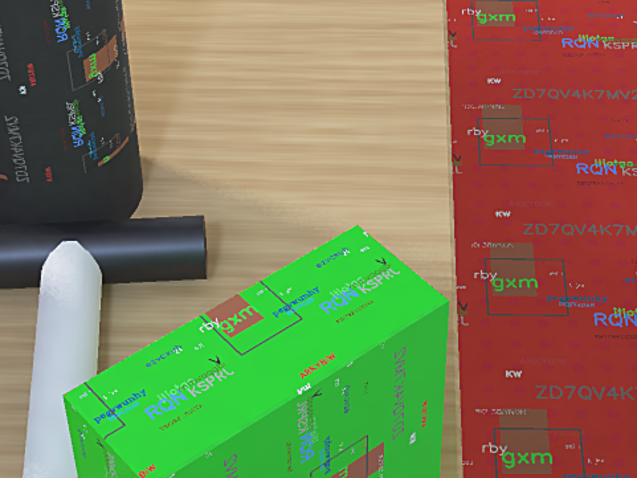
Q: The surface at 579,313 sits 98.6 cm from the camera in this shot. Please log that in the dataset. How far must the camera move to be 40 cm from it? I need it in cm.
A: 58.6 cm
